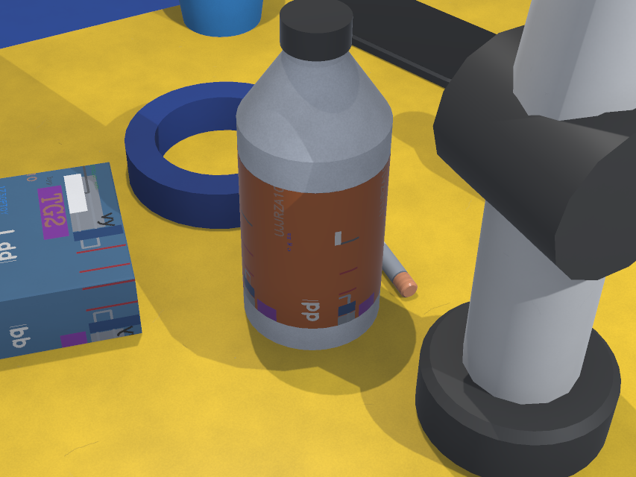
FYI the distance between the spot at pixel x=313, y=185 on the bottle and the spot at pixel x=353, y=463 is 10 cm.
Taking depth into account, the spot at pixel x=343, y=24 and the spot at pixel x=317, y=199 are 6 cm apart.
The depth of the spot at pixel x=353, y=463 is 38 cm.
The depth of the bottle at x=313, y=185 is 37 cm.
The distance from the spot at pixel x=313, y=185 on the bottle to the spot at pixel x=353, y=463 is 10 cm.
